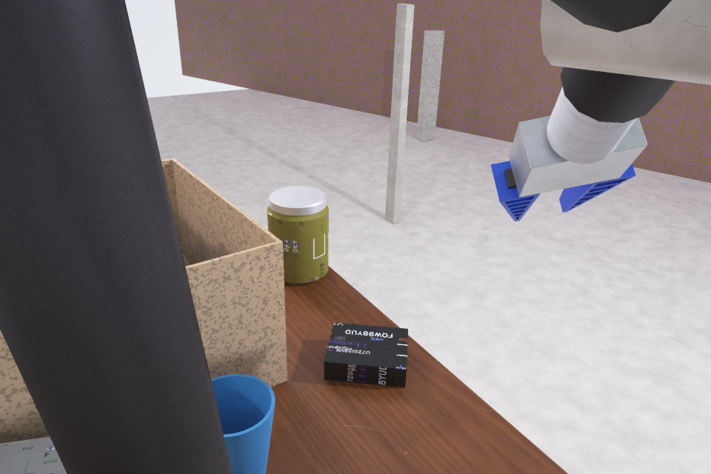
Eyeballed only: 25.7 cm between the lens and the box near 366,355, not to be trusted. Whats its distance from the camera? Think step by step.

Physical size ~ 8.8 cm
Endpoints: (327, 351), (406, 358)
Apparent size = sqrt((406 - 327)**2 + (358 - 351)**2) = 79 px
Focal length ~ 550 px
Distance from the camera = focal length * physical size / apparent size = 550 * 8.8 / 79 = 61.3 cm
